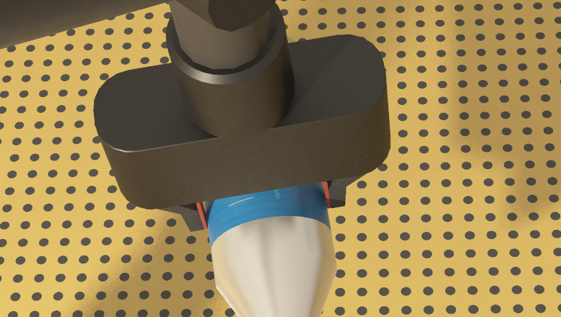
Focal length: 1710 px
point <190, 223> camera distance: 90.4 centimetres
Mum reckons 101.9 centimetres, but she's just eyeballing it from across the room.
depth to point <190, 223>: 90.4 centimetres
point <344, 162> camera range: 82.8 centimetres
